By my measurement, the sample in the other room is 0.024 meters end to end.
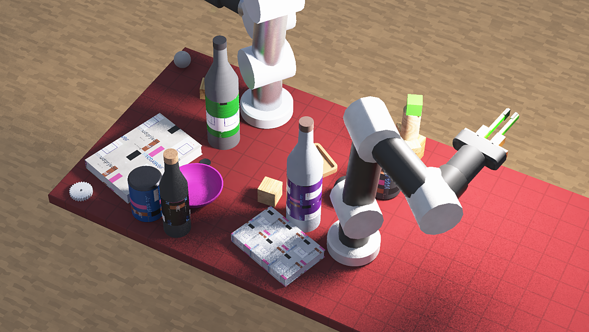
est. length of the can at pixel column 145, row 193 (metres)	0.12
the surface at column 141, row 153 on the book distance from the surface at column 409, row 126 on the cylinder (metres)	0.61
